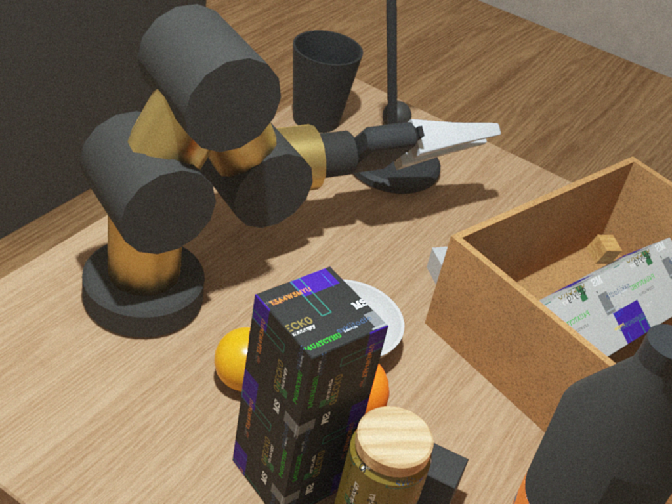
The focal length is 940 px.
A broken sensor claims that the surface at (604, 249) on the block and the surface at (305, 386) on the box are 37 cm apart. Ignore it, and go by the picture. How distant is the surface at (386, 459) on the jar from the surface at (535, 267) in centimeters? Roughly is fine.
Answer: 45 cm
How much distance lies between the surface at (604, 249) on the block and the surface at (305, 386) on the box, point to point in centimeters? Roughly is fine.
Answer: 47 cm
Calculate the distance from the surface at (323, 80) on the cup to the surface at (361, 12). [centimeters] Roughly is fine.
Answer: 231 cm
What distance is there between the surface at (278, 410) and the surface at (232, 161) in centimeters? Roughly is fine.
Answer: 28 cm
